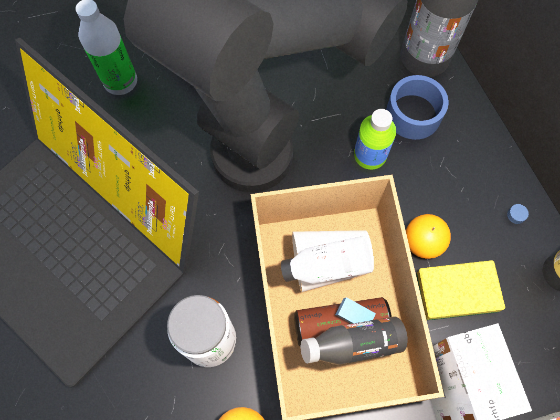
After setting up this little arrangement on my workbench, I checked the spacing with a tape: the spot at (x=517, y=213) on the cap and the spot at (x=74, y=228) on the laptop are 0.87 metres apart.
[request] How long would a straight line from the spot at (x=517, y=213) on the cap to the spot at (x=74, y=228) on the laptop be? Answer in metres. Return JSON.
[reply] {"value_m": 0.87}
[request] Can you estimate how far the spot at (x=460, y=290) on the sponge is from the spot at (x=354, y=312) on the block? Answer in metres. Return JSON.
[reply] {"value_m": 0.224}
